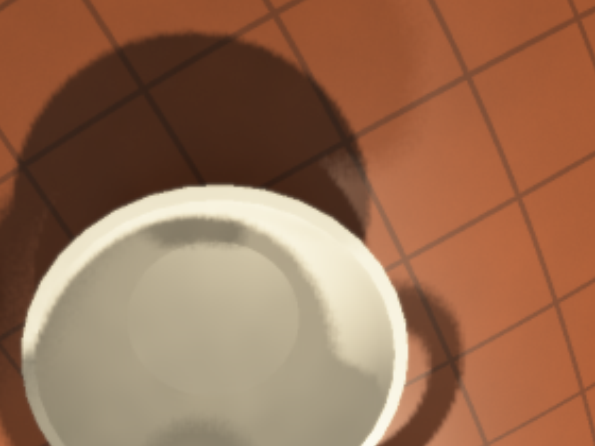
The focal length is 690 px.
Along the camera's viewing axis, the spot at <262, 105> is 16 centimeters out.
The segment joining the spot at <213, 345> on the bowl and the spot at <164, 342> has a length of 1.3 centimeters.
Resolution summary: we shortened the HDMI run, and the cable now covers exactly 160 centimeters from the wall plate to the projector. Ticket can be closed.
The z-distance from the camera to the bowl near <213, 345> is 17.3 centimeters.
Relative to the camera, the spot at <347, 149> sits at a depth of 16.6 centimeters.
